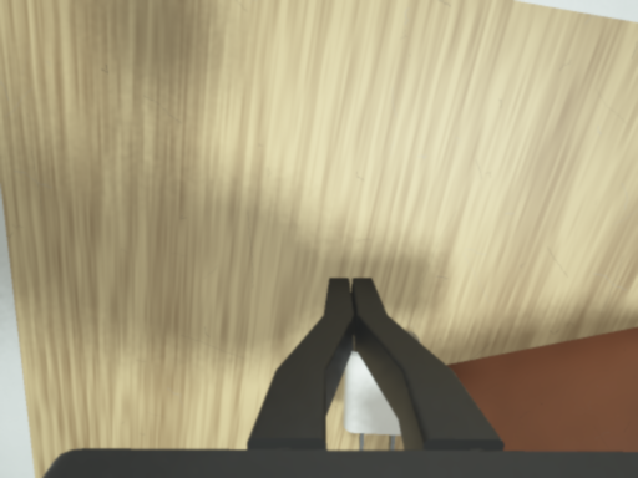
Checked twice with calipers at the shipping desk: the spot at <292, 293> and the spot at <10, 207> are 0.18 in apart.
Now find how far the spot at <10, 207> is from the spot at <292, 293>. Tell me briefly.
It looks closer to 4.4 in, so I'd double-check that 0.18 in.
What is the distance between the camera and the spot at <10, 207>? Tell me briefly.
5.8 in from the camera.
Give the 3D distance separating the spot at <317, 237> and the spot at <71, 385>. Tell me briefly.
I'd say 5.2 in.
